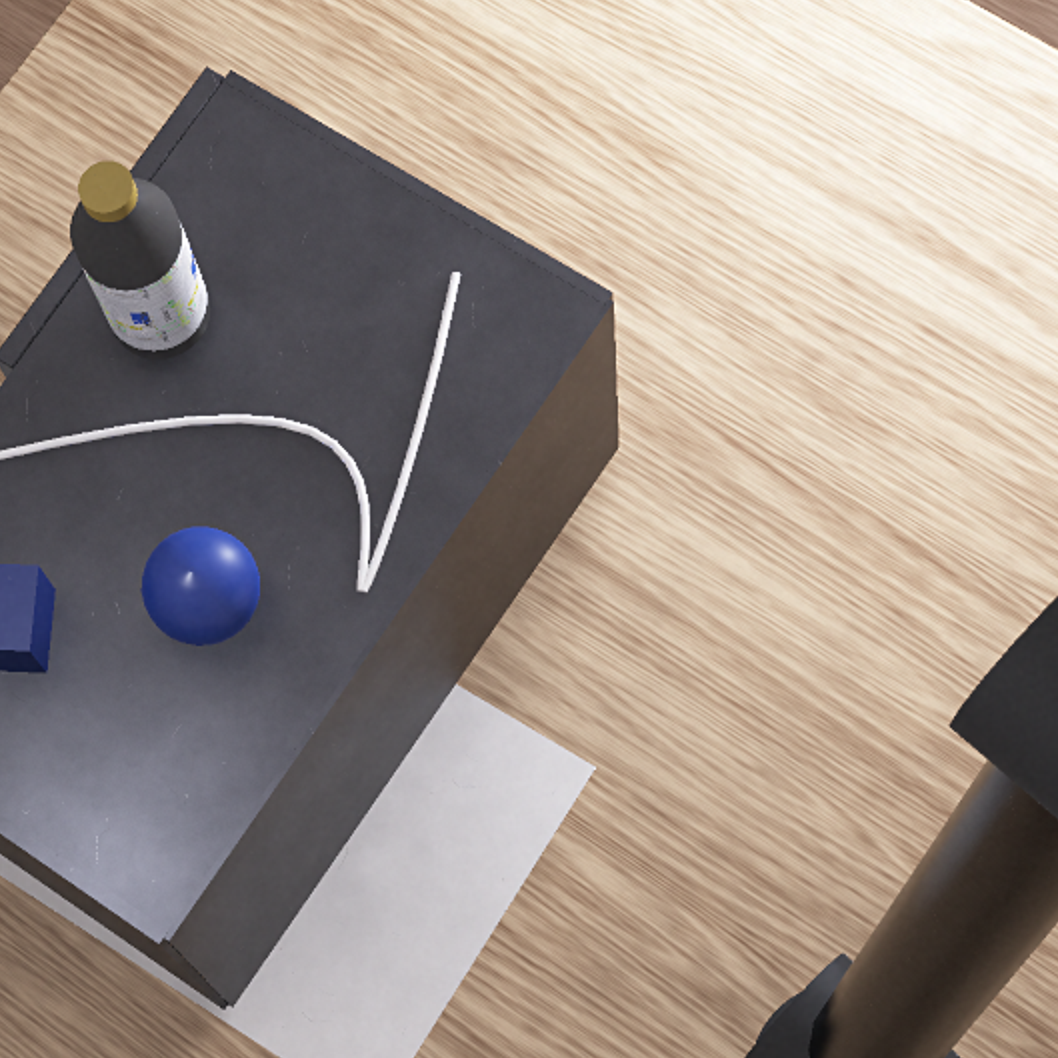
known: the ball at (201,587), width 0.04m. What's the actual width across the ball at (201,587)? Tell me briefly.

No need to estimate: it's 0.04m.

